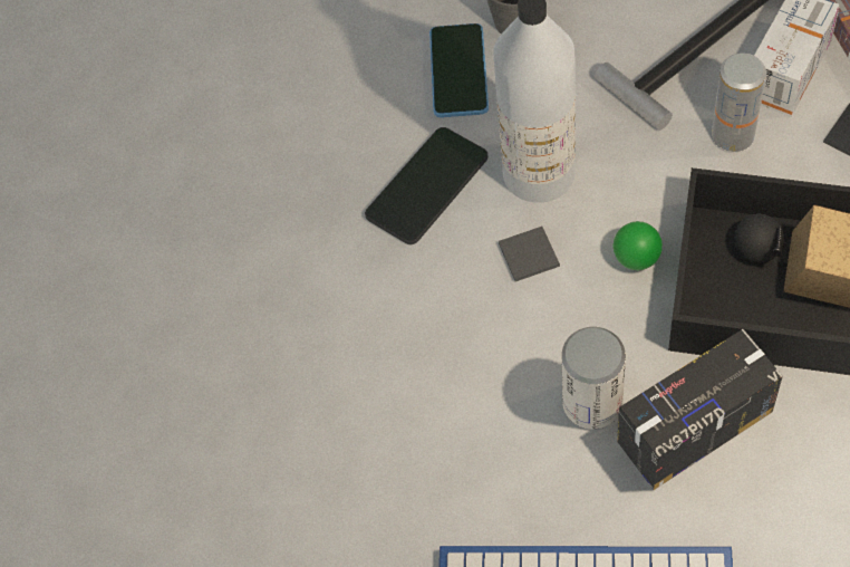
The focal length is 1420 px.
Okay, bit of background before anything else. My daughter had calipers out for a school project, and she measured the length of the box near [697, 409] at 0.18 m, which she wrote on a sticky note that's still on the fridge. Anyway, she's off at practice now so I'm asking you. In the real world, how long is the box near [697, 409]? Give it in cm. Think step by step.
Actual size: about 18.0 cm (as stated)
There's nothing to calculate: the length is 18.0 cm.
